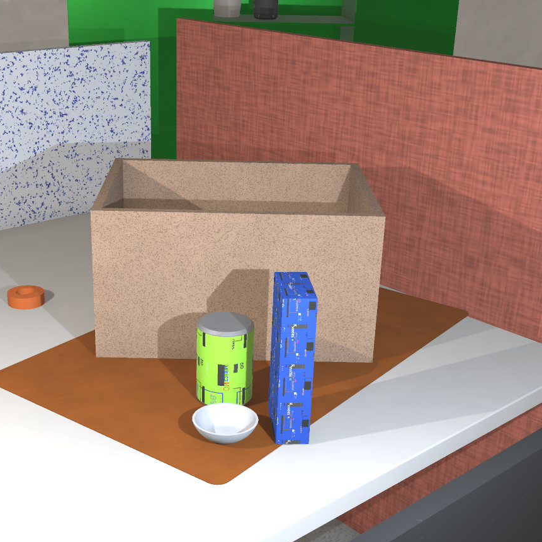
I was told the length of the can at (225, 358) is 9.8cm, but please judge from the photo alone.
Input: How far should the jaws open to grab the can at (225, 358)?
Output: 7.2cm.
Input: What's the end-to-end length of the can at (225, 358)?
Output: 11.8cm.
